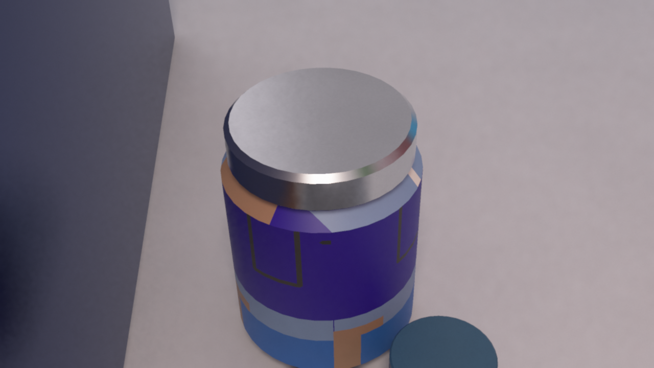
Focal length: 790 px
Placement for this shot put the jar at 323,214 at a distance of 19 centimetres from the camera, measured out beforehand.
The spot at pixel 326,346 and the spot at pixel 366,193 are 5 centimetres apart.
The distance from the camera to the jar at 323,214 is 19 centimetres.
